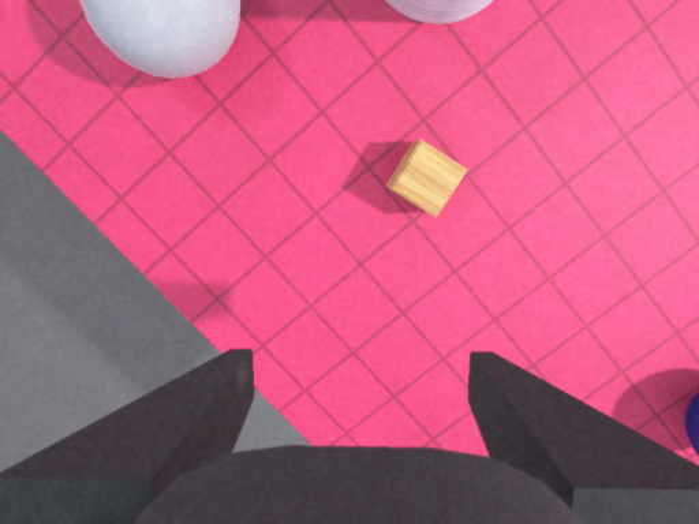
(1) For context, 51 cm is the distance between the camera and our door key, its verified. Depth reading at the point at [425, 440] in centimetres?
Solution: 28.9 cm
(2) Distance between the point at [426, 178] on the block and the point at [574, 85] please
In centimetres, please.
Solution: 9.8 cm
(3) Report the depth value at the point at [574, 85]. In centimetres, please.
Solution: 24.2 cm
